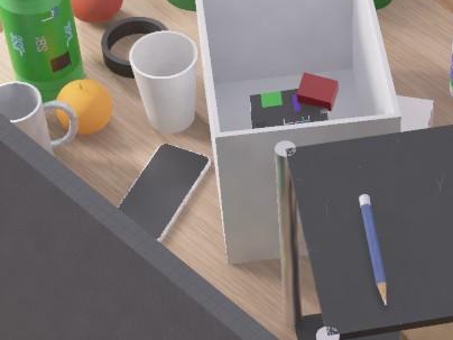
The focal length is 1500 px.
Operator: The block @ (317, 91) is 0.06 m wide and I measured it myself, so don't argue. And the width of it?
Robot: 0.06 m.
